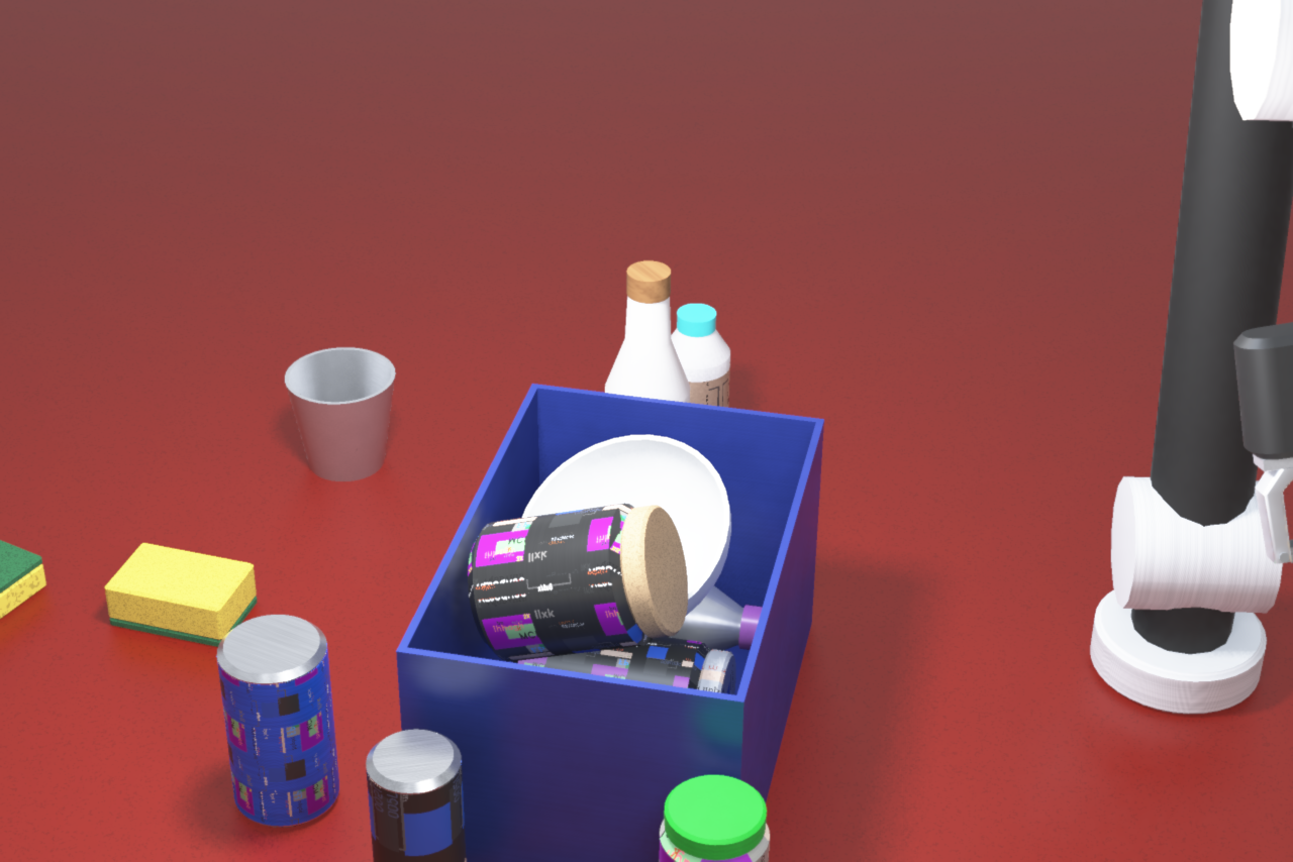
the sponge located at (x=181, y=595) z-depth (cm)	151
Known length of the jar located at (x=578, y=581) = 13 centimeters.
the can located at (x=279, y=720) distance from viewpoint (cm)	130
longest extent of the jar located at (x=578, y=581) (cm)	13
